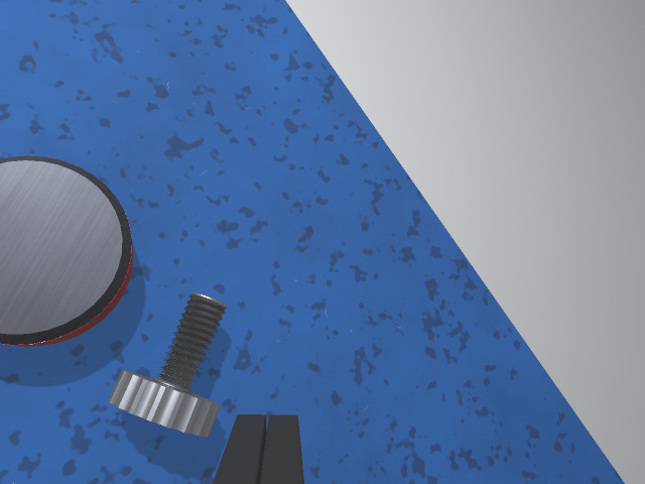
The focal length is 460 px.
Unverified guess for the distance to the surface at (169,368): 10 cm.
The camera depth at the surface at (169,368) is 20 cm.
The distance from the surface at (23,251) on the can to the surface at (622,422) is 185 cm.
